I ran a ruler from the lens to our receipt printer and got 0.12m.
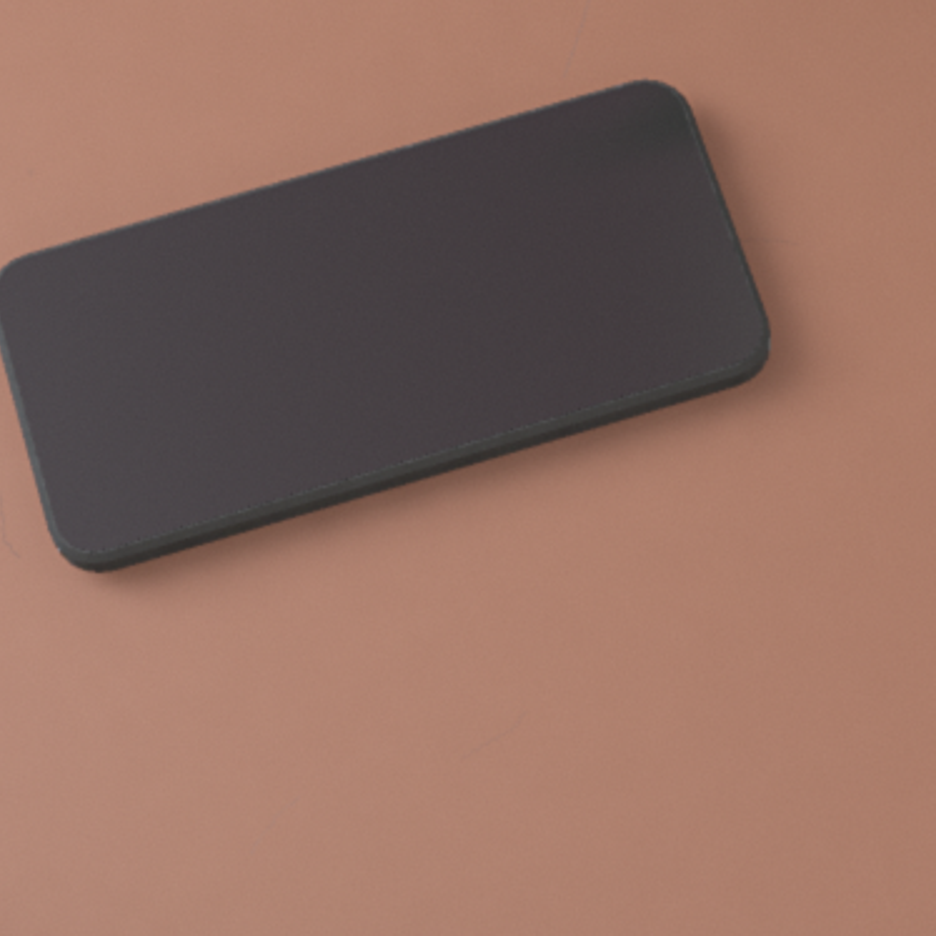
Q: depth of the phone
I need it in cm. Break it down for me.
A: True size ≈ 15.8 cm
Edge pixels: (21, 426), (731, 223)
Size in pixels = √((731 − 21)² + (426 − 223)²) = 738 px
Focal length ≈ 3170 px
Distance from the camera = focal length × true size ÷ size in pixels = 3170 × 15.8 ÷ 738 = 67.9 cm
